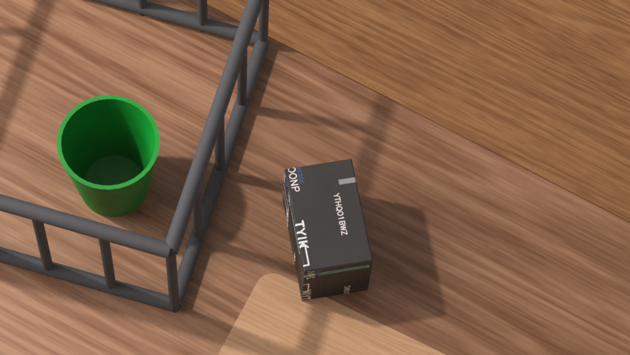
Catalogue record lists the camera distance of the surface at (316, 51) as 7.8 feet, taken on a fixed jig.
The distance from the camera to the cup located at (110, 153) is 5 feet.
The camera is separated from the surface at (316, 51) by 7.8 feet.
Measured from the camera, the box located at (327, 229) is 4.8 feet away.
